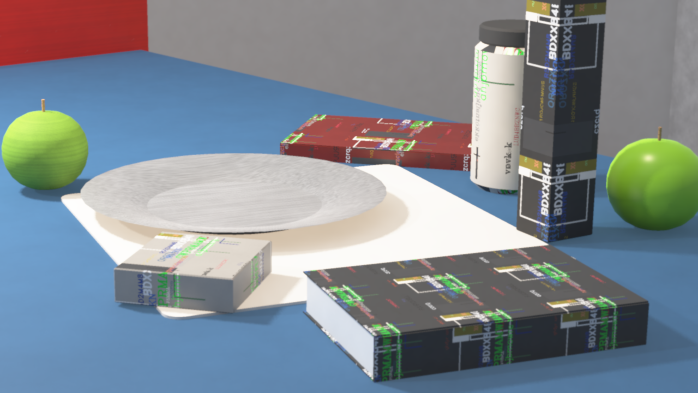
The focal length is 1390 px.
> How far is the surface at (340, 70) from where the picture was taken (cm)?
Depth: 431.4 cm.
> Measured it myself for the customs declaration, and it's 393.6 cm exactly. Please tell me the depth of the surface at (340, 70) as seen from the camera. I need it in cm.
Based on your figure, 393.6 cm.
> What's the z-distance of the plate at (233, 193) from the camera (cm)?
The camera is 103.7 cm from the plate at (233, 193).
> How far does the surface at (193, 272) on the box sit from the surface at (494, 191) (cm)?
I get 33.6 cm.
